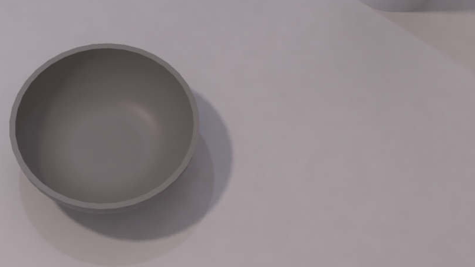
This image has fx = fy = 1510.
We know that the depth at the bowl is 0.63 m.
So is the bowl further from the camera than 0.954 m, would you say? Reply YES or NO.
NO
